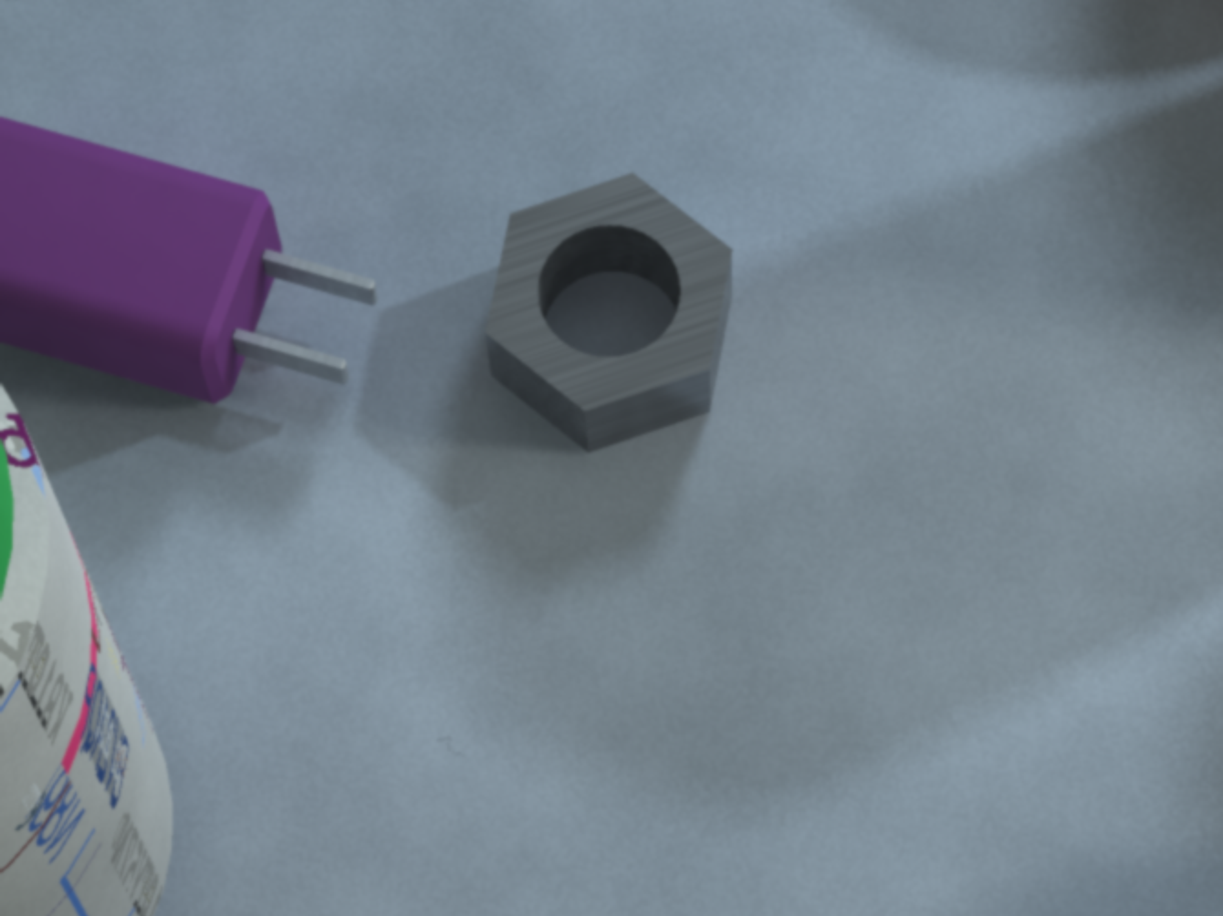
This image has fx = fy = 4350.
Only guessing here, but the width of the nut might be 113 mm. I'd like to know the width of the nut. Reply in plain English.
Just about 33 mm.
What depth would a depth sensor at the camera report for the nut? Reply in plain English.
Estimated at 623 mm.
